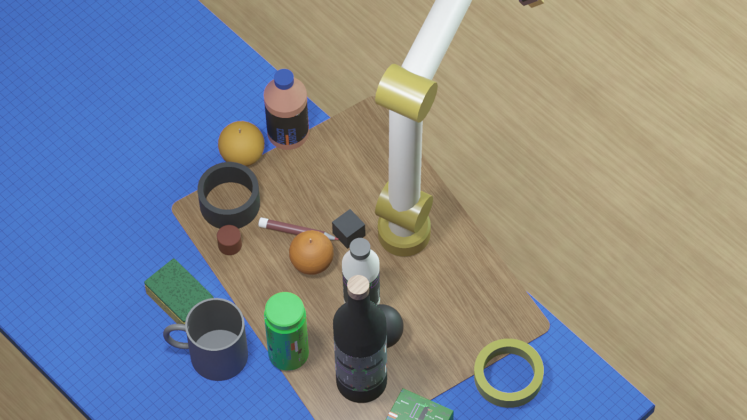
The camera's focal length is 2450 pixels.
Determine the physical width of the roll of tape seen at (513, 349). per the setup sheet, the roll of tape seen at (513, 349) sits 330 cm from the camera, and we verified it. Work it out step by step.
Depth = 330.0 cm (as stated)
Endpoints: (474, 373), (543, 373)
Span in the image = 543 − 474 = 69 px
Real span = depth × span in the image ÷ focal length = 330.0 × 69 ÷ 2450 = 9.3 cm
